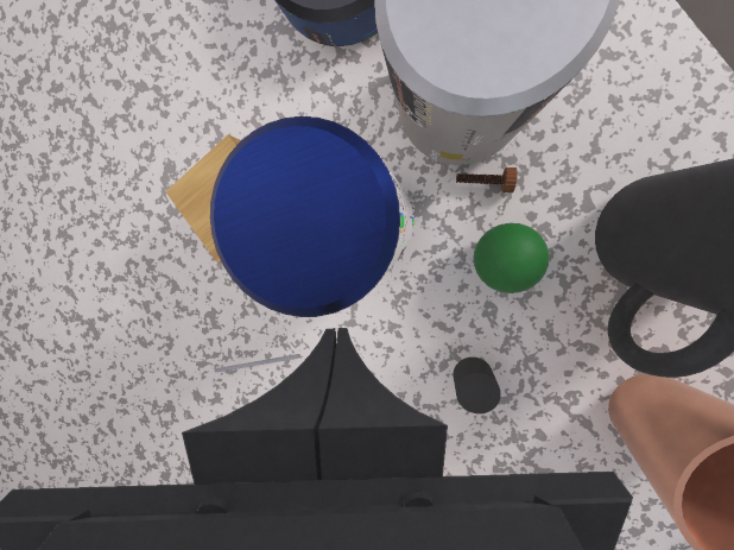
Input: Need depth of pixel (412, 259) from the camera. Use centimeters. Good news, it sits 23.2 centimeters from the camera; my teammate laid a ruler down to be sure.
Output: 23.2 centimeters
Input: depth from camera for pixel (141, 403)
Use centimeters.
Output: about 28.4 centimeters
